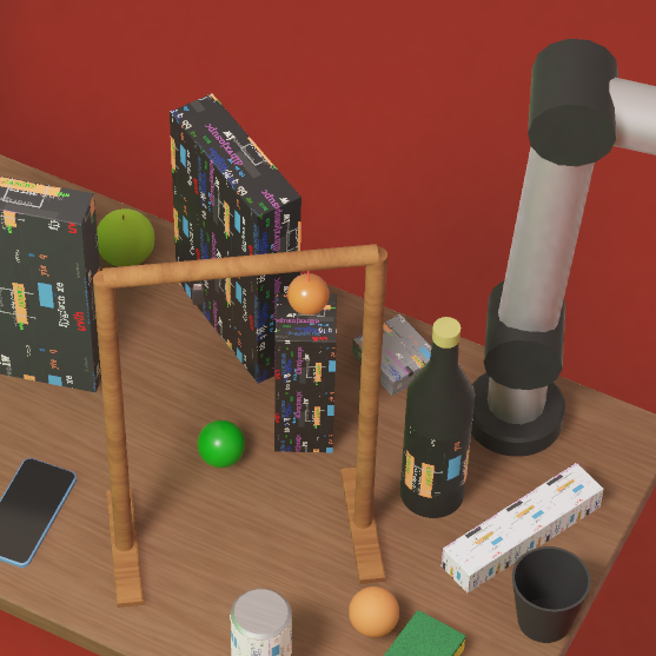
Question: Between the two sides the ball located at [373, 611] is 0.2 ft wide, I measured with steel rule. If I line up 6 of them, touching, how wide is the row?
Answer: 1.2 ft.

